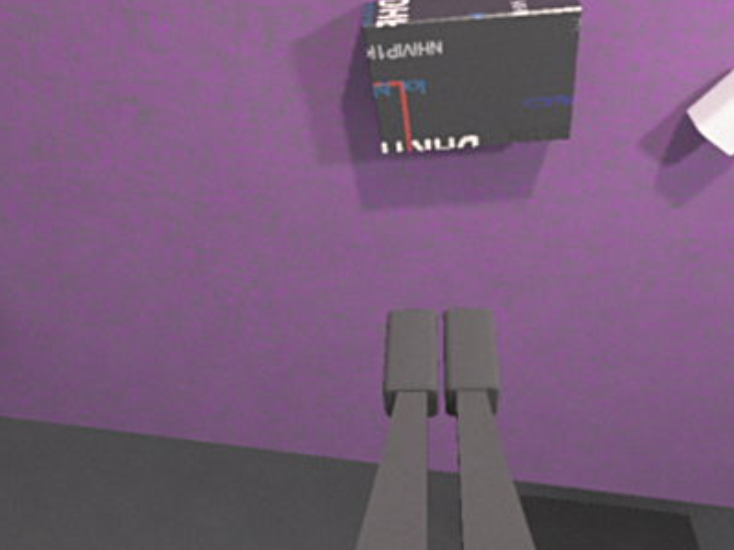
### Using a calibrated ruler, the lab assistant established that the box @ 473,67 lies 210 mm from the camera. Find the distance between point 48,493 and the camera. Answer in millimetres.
1731 mm

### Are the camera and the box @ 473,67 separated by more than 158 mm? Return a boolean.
True

